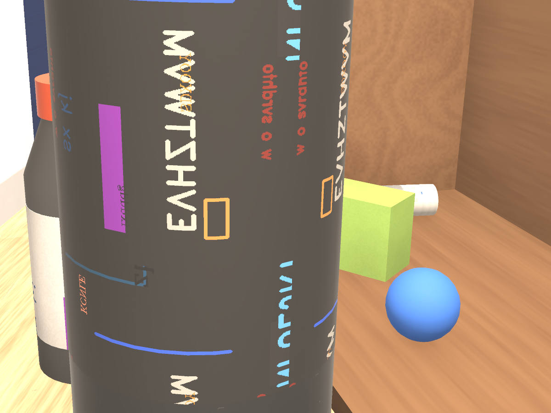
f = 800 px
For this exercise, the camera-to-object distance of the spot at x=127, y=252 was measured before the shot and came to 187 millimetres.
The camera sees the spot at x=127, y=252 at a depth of 187 millimetres.
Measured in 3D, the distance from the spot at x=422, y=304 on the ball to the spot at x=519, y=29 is 175 millimetres.
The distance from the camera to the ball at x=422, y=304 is 270 millimetres.
